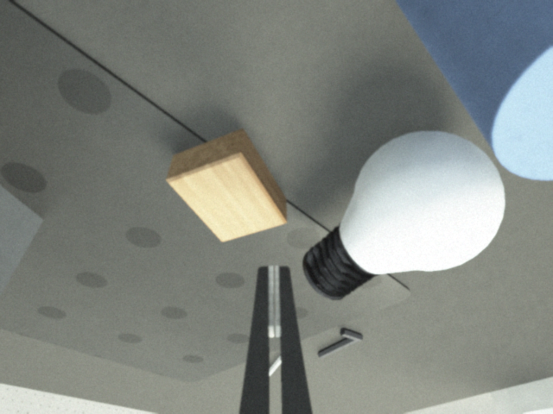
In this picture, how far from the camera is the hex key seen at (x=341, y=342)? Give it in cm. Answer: Estimated at 27.1 centimeters.
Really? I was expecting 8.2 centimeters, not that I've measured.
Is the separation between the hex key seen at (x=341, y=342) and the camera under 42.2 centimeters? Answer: Yep
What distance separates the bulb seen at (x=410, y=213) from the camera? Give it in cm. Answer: The depth is 10.8 centimeters.
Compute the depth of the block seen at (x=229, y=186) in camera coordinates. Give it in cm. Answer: Close to 13.4 centimeters.
